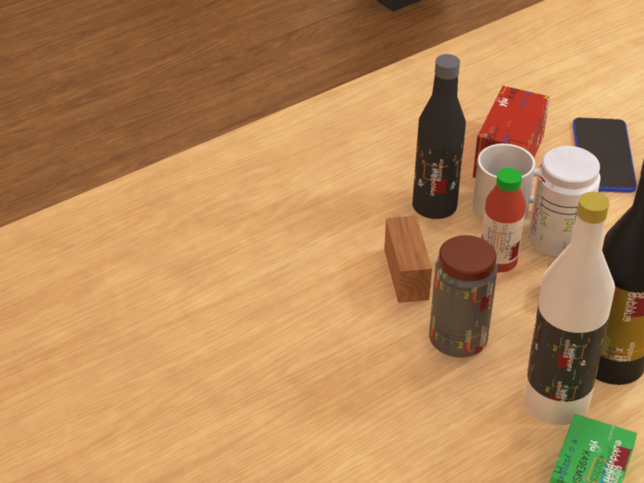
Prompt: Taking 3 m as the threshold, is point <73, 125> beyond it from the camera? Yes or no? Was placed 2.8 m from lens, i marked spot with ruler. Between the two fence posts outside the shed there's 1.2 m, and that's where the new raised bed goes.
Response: no

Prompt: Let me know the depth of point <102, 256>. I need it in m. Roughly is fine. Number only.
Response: 1.6

